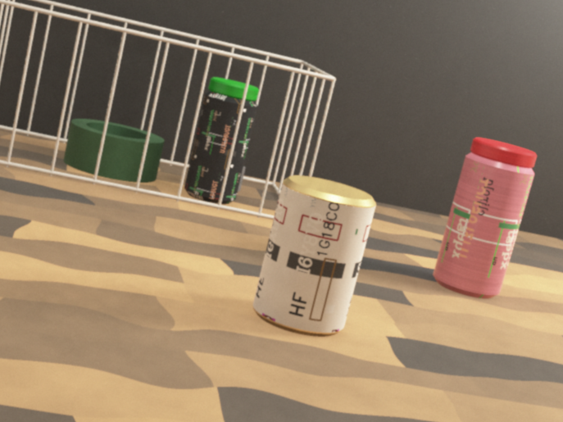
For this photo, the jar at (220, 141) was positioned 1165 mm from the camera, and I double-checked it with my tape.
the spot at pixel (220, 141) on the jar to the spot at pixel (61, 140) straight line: 275 mm
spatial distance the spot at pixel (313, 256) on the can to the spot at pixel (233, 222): 356 mm
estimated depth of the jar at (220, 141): 1165 mm
